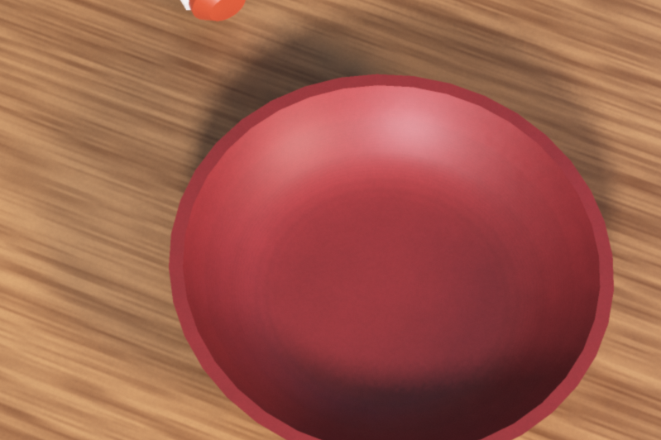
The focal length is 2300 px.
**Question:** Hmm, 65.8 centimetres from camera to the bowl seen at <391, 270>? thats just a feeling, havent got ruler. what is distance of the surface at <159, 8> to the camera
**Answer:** ~54.5 centimetres

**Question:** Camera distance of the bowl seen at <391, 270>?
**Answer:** ~50.9 centimetres

